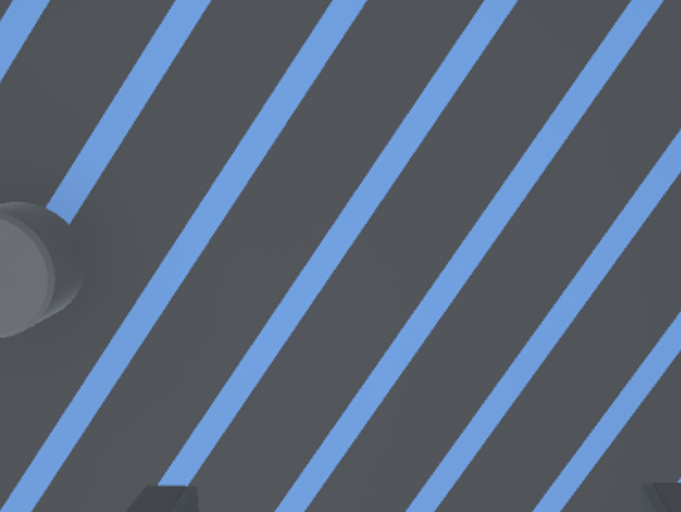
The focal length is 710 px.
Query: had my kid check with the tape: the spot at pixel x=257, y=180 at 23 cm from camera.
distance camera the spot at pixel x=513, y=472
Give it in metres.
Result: 0.243
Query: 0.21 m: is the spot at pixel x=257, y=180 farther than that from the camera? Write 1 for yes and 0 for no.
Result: 1
